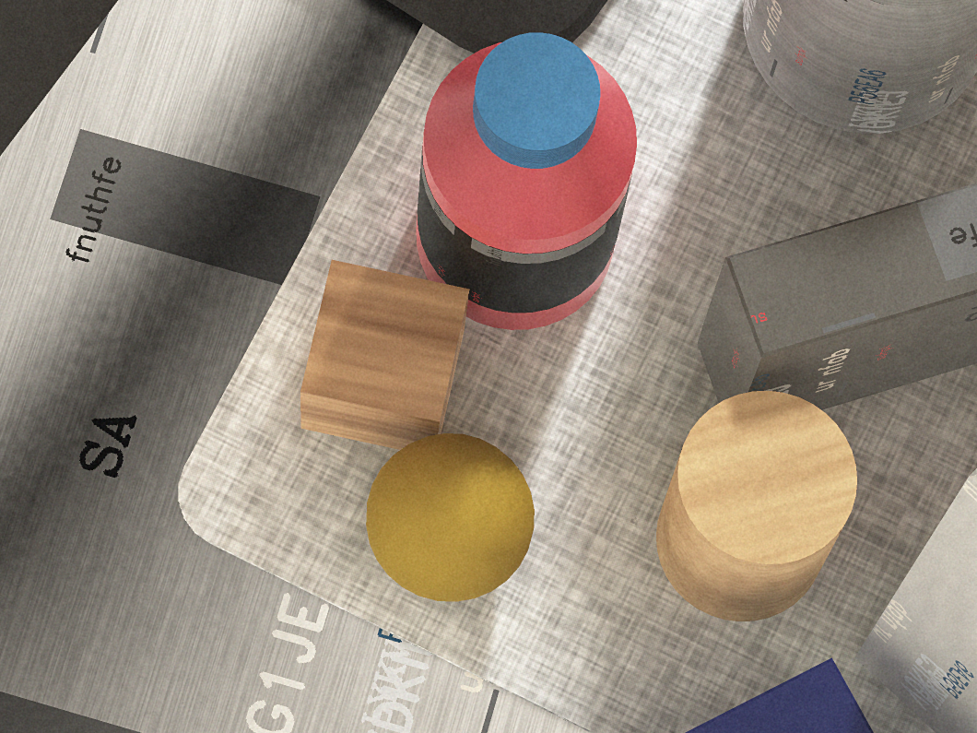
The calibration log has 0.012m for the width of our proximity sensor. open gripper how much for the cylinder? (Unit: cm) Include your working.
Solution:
Distance ≈ 92.6 cm
Endpoints: (675, 466), (833, 545)
Size in the image = √((833 - 675)² + (545 - 466)²) = 177 px
Focal length ≈ 3810 px
True size = distance · size in the image / focal length = 92.6 · 177 / 3810 = 4.3 cm
